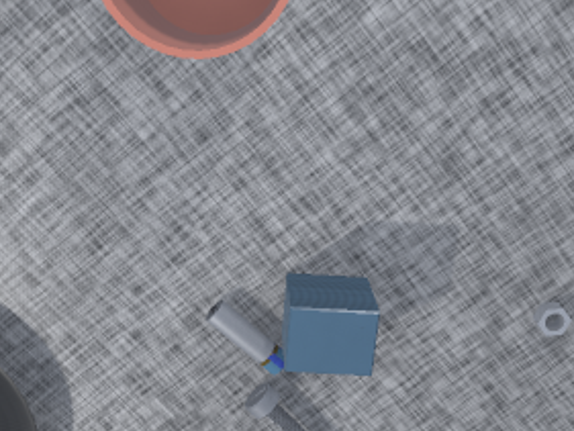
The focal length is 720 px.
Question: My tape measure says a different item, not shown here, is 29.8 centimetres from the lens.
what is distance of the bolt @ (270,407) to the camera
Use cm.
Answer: 39.7 centimetres

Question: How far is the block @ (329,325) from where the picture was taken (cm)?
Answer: 35.3 centimetres

